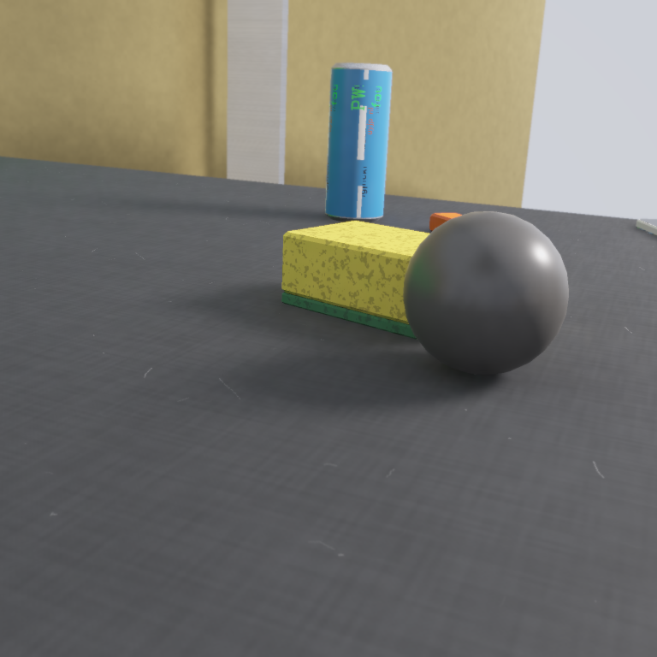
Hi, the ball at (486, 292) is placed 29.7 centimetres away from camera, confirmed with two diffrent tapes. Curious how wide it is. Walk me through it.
Depth = 29.7 cm (given)
Edges: (403, 292), (568, 292)
Size in pixels = 568 - 403 = 165 px
Focal length ≈ 760 px
Physical size = depth · size in pixels / focal length = 29.7 · 165 / 760 = 6.4 cm
